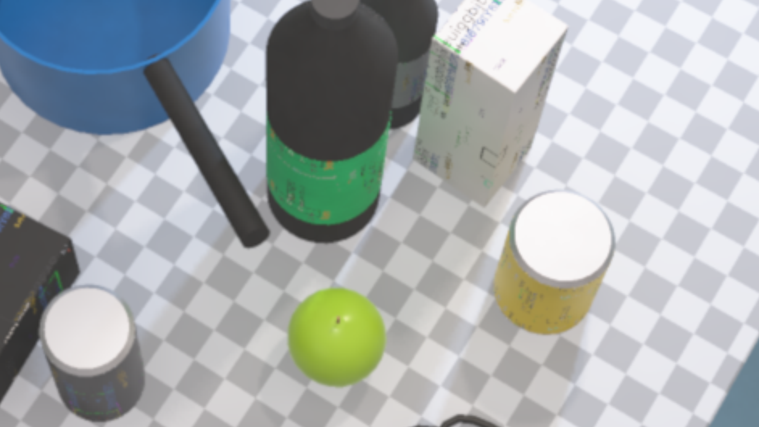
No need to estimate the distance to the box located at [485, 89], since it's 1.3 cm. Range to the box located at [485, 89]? Roughly 1.28 meters. The 1.3 cm figure must have the wrong number or unit.
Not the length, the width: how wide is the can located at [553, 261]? 0.07 meters
